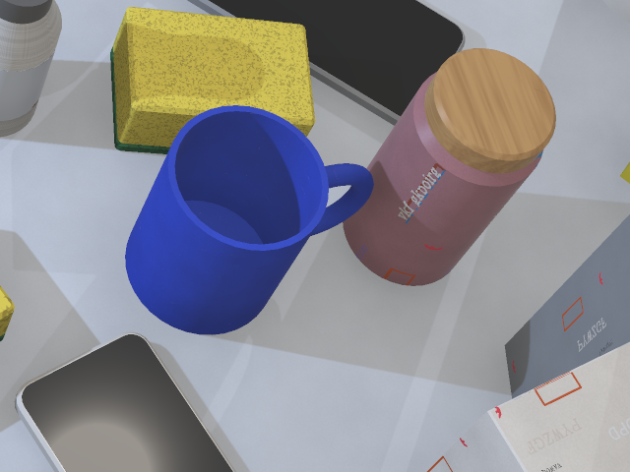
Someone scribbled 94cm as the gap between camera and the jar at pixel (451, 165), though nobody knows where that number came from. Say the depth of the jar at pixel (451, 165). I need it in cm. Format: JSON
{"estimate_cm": 76}
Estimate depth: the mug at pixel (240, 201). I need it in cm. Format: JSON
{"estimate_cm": 82.7}
